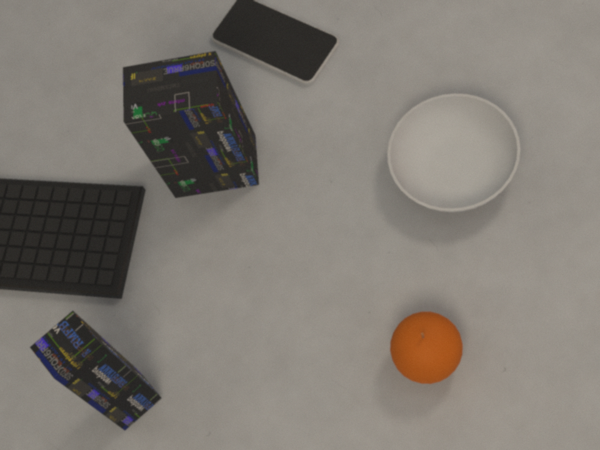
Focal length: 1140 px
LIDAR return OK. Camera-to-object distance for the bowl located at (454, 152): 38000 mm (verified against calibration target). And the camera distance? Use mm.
38000 mm can't be right. It looks like about 1223 mm.

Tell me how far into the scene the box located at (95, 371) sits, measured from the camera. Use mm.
About 1042 mm.

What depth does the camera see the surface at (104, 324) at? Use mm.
About 1224 mm.

